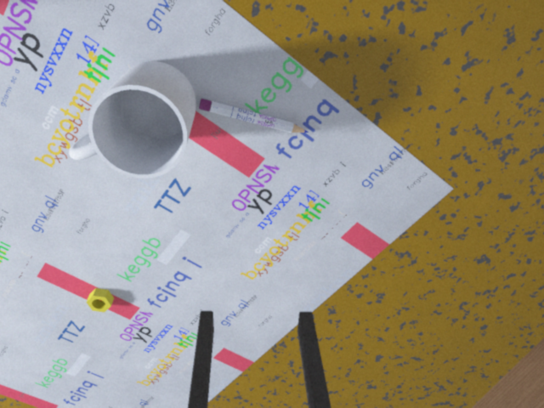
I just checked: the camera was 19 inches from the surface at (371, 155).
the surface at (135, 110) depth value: 16.7 inches
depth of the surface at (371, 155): 19 inches
